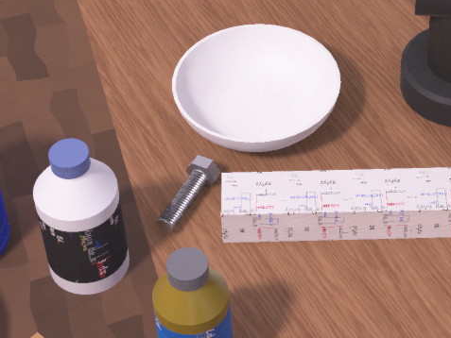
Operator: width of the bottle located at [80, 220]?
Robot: ~0.063 m.
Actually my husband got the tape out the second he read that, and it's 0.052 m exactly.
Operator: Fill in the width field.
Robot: 0.052 m.
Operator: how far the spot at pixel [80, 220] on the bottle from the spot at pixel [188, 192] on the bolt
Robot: ~0.112 m.
